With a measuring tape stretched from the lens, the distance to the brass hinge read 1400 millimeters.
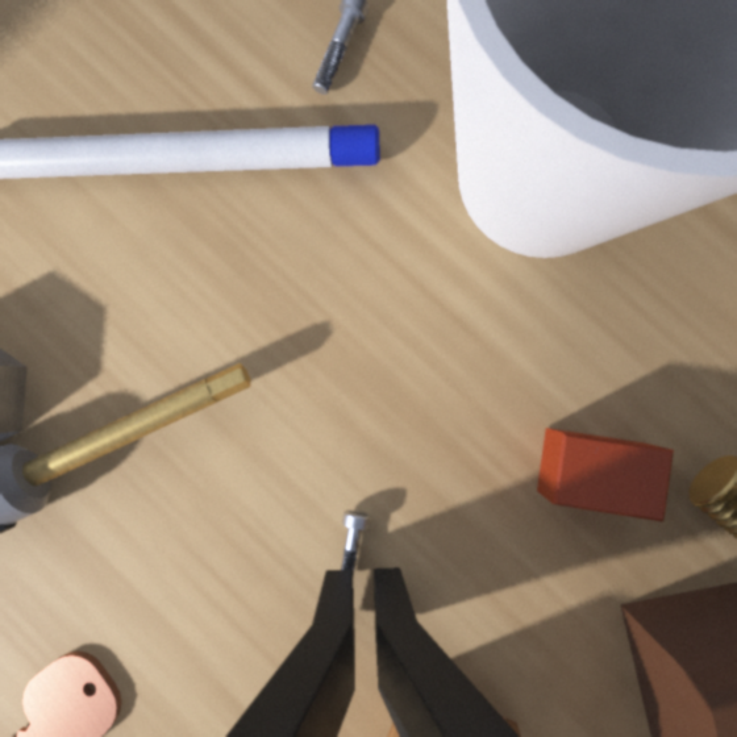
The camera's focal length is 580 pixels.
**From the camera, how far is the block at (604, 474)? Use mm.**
Approximately 138 millimeters.

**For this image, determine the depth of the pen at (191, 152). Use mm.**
Approximately 156 millimeters.

